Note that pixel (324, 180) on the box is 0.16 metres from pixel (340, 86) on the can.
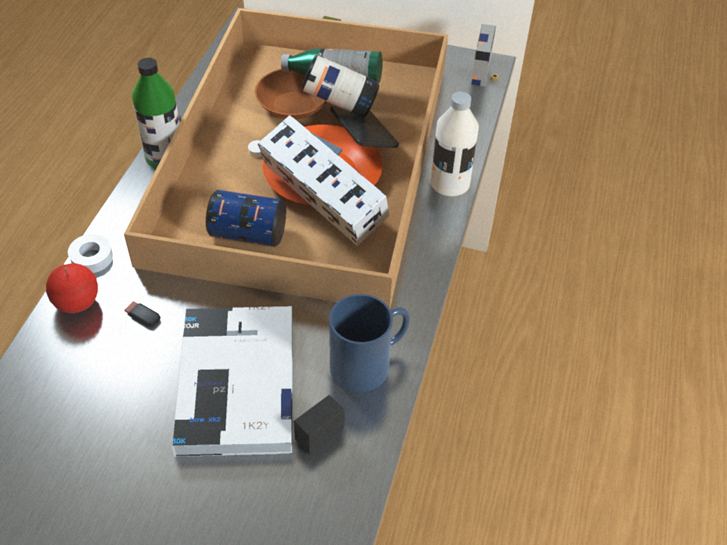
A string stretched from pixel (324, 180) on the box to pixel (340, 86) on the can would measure 0.16 metres.
